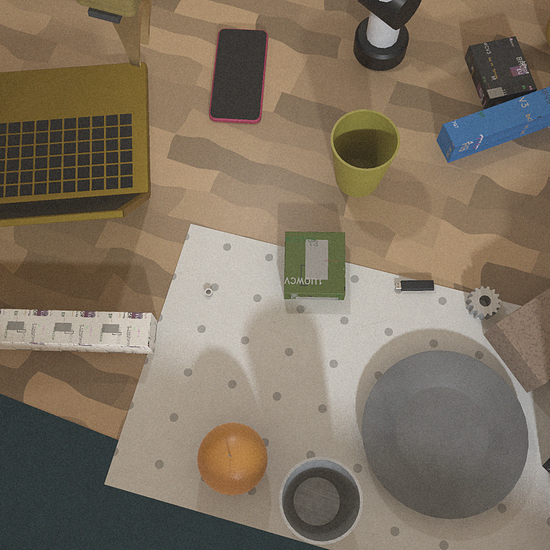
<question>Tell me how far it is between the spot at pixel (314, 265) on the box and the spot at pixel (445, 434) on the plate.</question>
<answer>25.4 centimeters</answer>
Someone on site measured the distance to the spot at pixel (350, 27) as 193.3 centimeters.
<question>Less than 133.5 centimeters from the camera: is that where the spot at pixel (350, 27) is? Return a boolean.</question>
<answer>false</answer>
